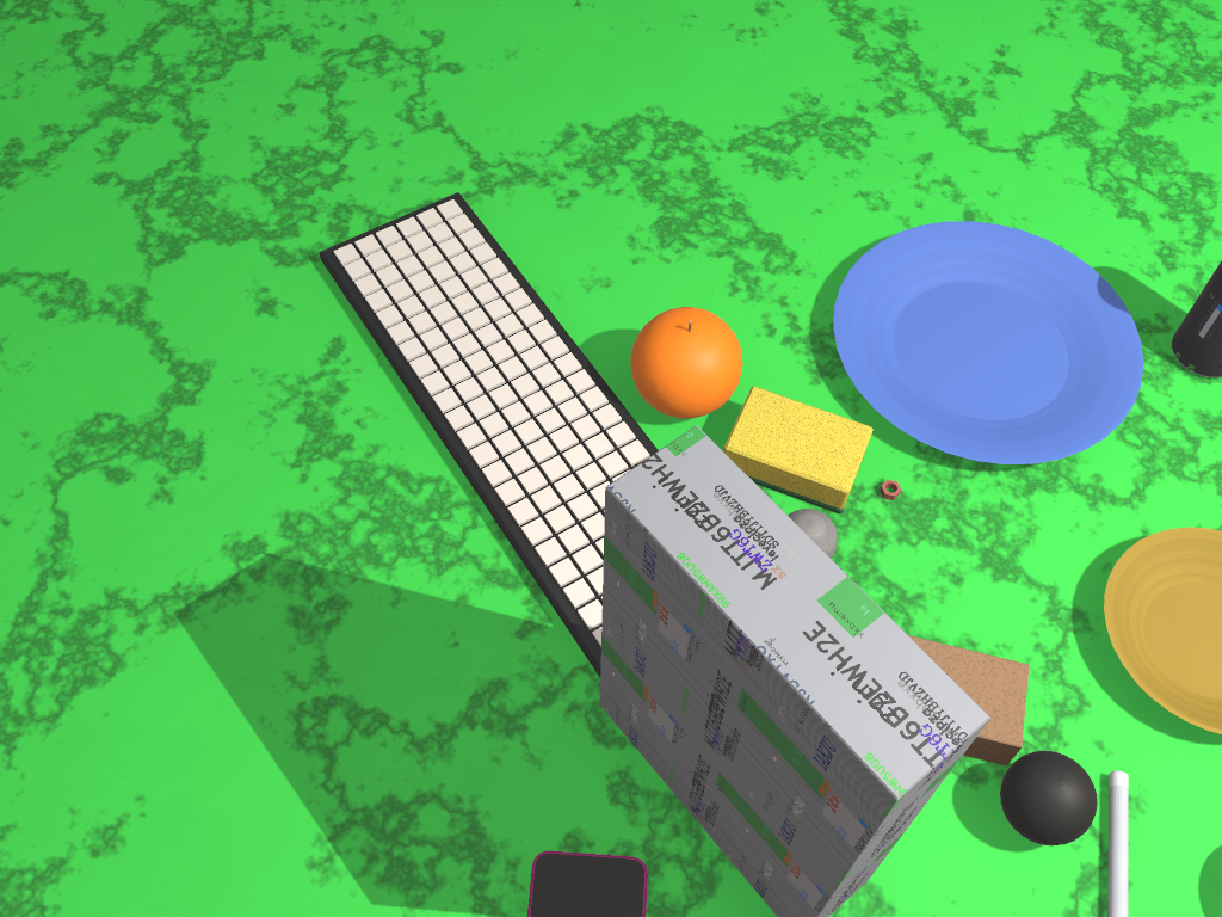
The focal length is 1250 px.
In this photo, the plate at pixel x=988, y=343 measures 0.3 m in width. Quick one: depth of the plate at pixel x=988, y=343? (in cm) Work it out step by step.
Real size ≈ 30.0 cm (as stated)
Endpoints: (838, 292), (1138, 393)
Size in the image = √((1138 - 838)² + (393 - 292)²) = 317 px
Distance from the camera = focal length × real size / size in the image = 1250 × 30.0 / 317 = 118.3 cm
